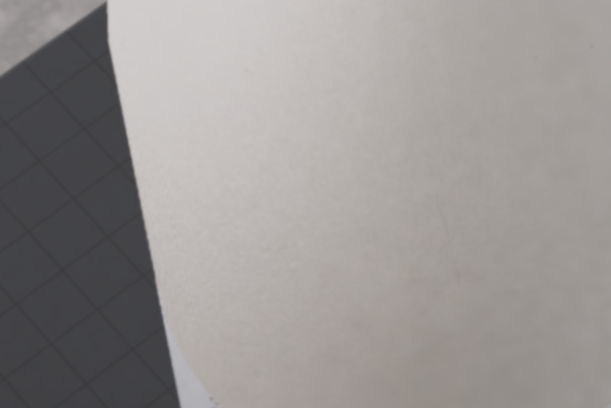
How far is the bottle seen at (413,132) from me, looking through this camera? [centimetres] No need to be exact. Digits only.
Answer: 40
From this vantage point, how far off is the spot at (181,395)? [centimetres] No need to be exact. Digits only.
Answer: 52
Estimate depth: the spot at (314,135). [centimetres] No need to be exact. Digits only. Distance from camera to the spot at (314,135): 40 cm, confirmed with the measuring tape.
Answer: 40
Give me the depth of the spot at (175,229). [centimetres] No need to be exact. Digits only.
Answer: 44
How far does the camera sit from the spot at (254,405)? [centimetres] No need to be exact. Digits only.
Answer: 47
